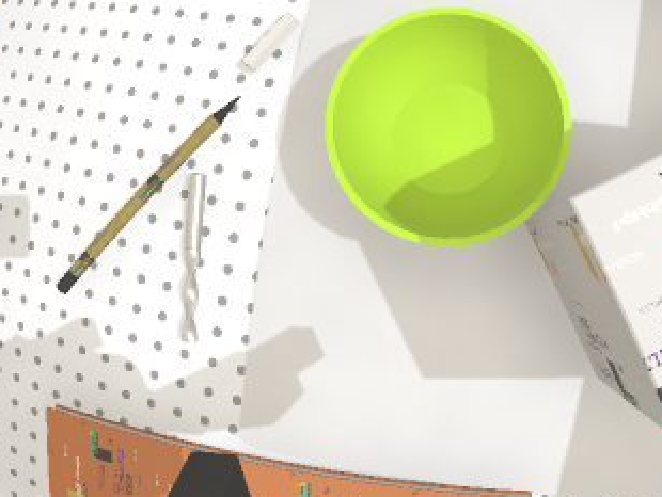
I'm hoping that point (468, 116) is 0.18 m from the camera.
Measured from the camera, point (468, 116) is 0.24 m away.
